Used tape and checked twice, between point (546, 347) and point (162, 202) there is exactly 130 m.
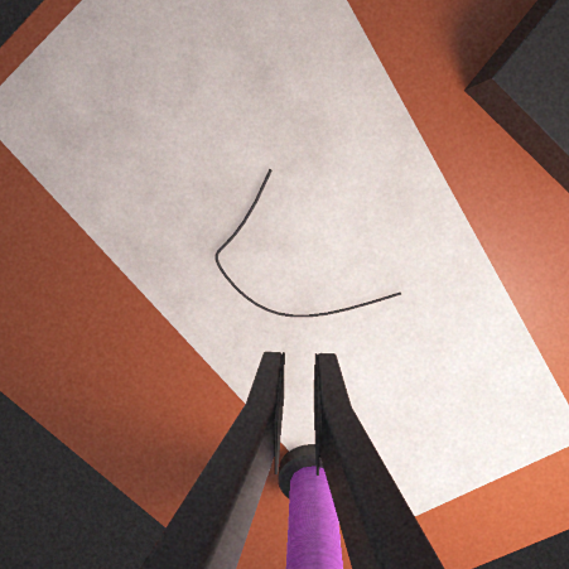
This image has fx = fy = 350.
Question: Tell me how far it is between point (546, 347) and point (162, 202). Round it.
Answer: I think there's been a mix-up: it looks like 0.45 m, not 130 m.

